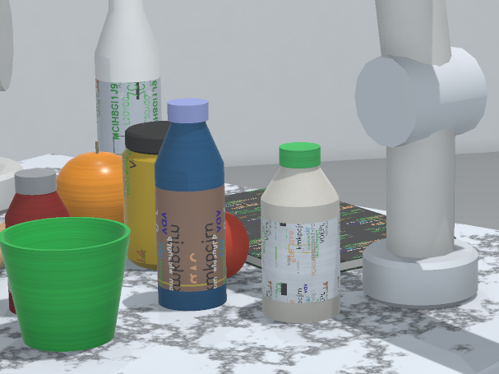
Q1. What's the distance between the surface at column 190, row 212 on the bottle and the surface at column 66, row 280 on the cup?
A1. Roughly 5 in.

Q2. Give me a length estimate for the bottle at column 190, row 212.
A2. Roughly 6.2 in.

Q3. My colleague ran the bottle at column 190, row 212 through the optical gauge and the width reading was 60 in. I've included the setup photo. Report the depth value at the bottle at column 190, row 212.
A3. Roughly 48.9 in.

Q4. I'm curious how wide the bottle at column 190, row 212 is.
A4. It looks closer to 2 in, so I'd double-check that 60 in.

